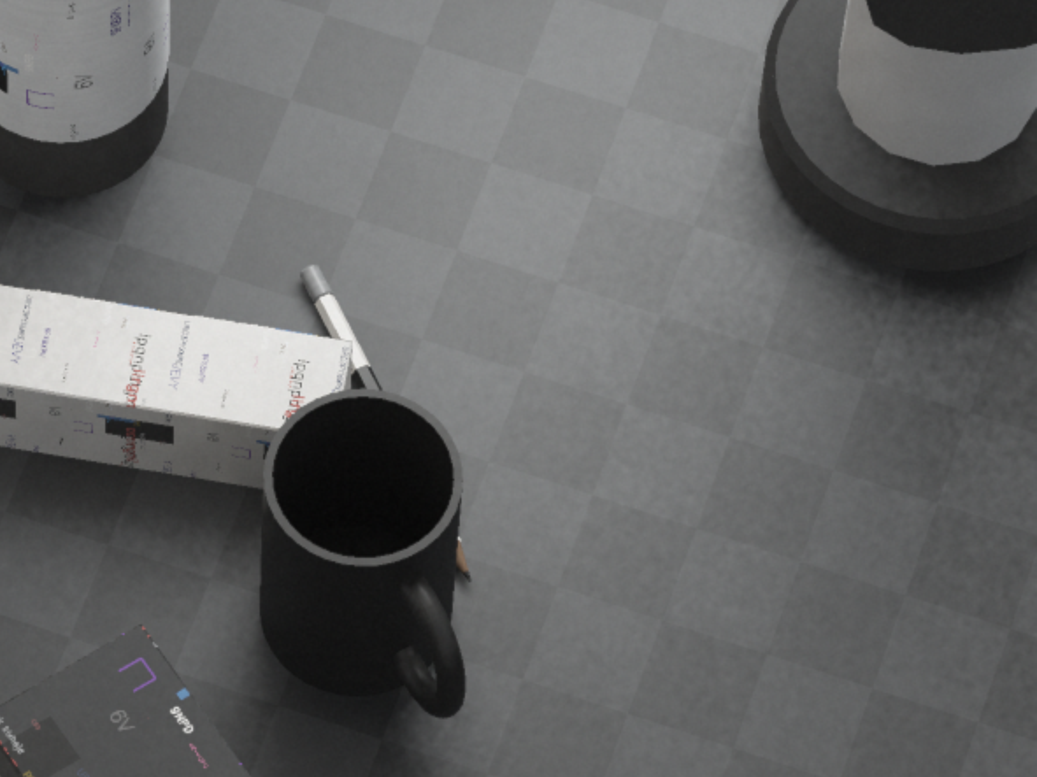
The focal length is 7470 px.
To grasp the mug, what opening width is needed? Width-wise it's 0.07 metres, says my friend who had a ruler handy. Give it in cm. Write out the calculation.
Actual size = 7.0 cm (given)
No estimate is needed, so the answer is 7.0 cm.
